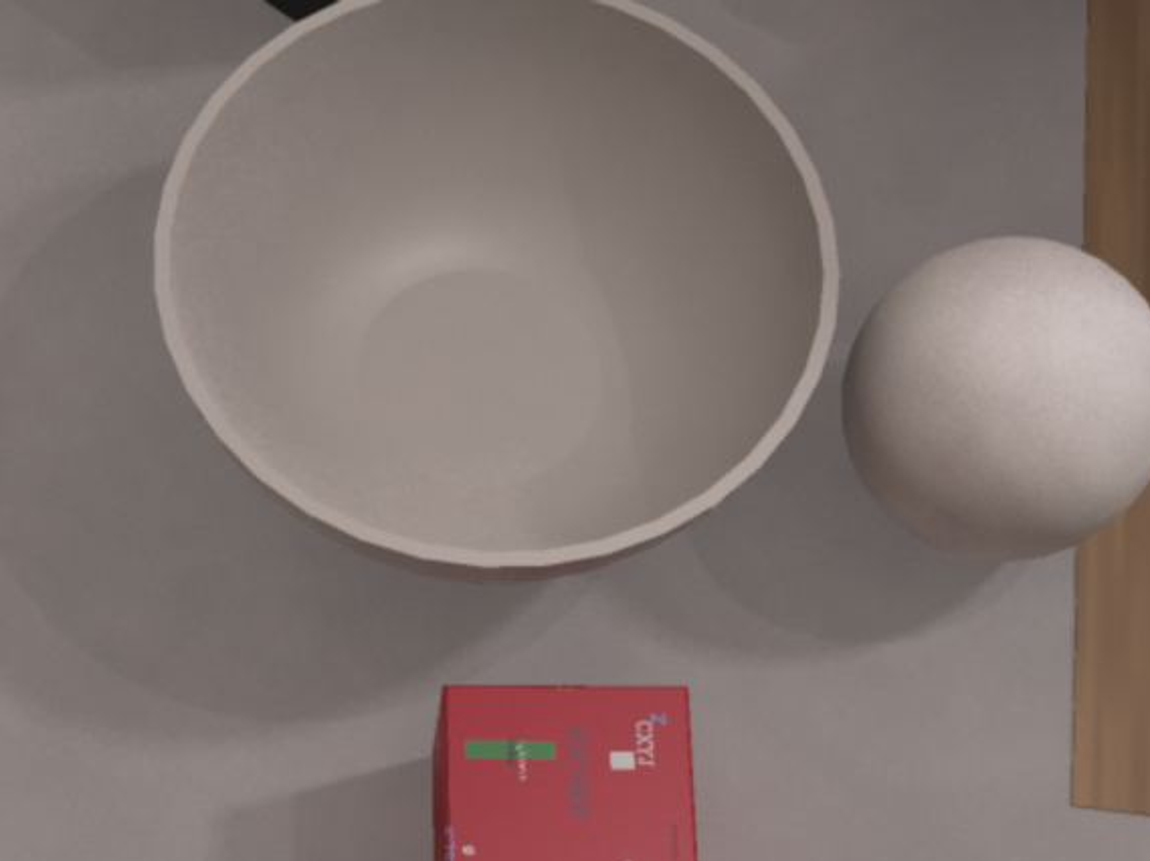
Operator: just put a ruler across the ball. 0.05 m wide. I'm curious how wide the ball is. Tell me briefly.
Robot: 0.05 m
